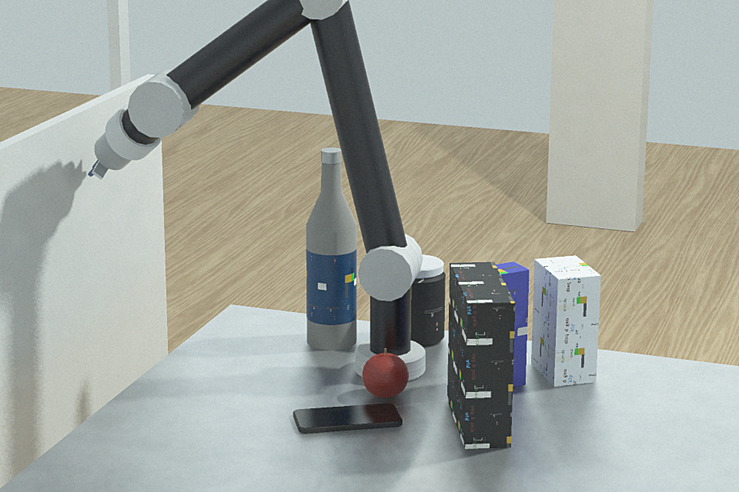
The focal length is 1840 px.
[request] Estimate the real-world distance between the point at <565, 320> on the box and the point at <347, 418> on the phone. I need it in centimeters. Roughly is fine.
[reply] 35 cm.
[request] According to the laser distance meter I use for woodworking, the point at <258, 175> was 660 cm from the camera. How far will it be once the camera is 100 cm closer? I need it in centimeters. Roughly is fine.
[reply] 560 cm.
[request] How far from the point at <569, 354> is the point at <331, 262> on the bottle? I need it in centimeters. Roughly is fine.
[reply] 38 cm.
